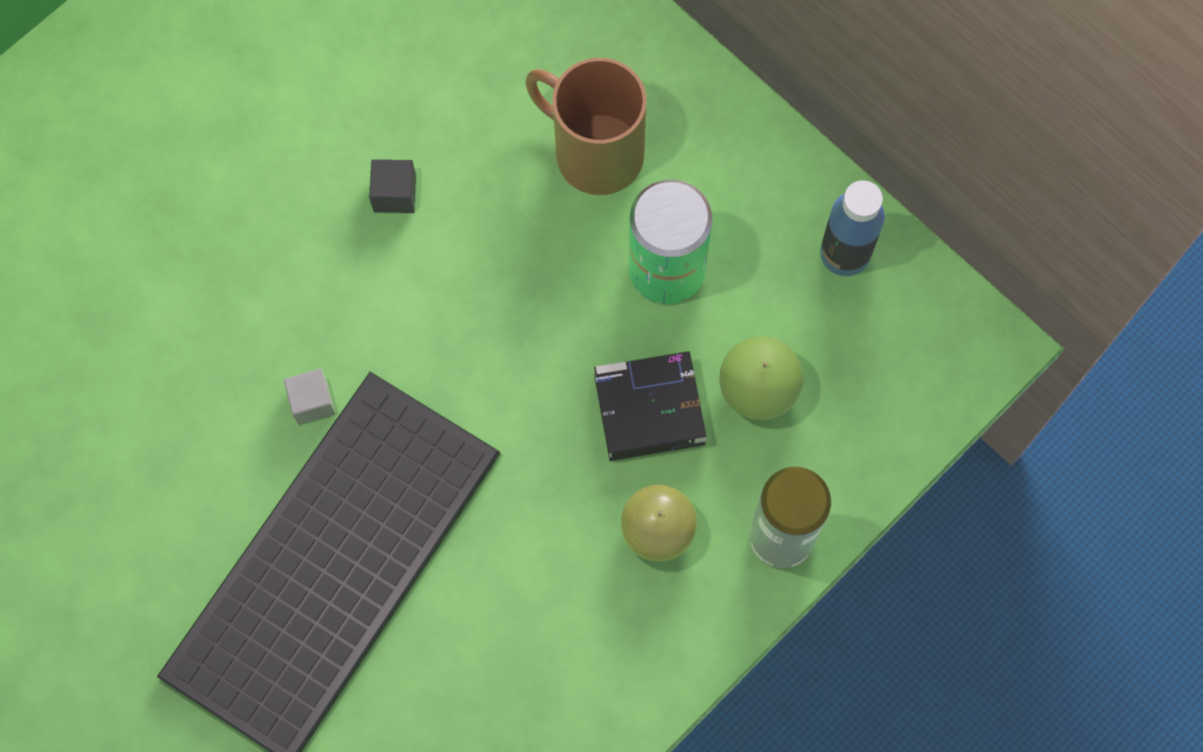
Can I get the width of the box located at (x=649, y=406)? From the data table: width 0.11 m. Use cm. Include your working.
Actual span: about 11.0 cm (as stated)
So the width is 11.0 cm.
